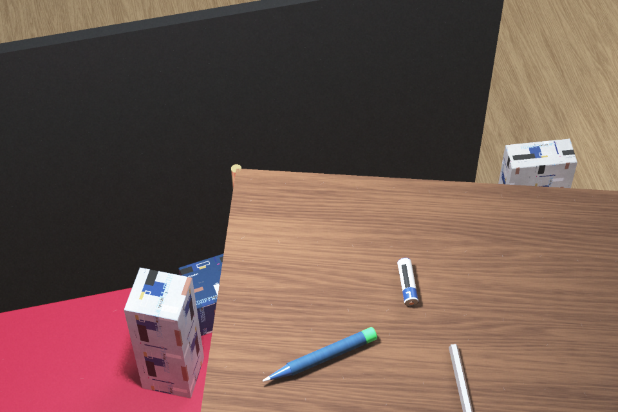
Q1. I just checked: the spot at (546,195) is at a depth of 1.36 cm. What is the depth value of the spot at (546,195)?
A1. Roughly 1.36m. The 1.36 cm figure must have the wrong number or unit.

